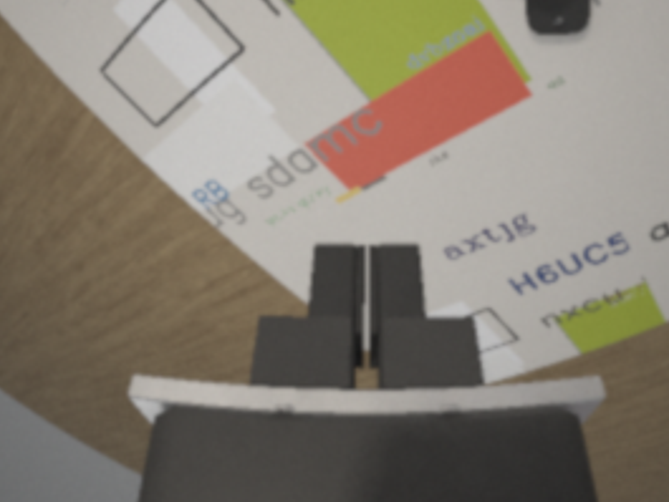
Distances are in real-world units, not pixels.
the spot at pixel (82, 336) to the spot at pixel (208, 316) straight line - 34.7 in
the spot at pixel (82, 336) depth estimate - 88.7 in
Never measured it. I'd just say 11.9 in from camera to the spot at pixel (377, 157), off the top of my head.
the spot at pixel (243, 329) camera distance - 72.6 in
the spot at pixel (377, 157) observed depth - 8.4 in
